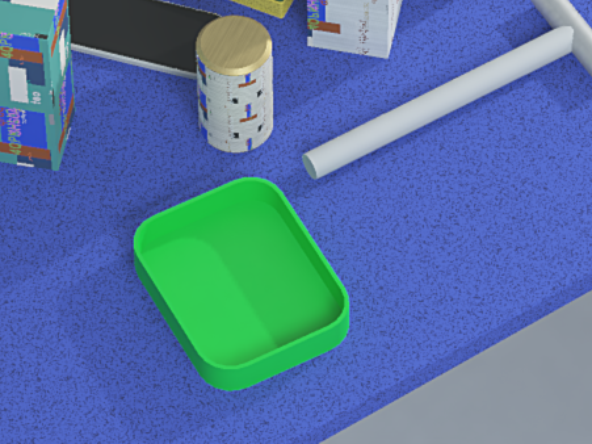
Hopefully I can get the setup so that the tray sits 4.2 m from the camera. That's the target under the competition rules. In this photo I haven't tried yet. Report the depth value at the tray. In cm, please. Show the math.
Real size: about 15.2 cm
Opposite edges: (169, 327), (311, 239)
Size in the image = sqrt((311 - 169)^2 + (327 - 239)^2) = 167 px
Focal length: about 4920 px
Depth = focal length * real size / size in the image = 4920 * 15.2 / 167 = 447.8 cm
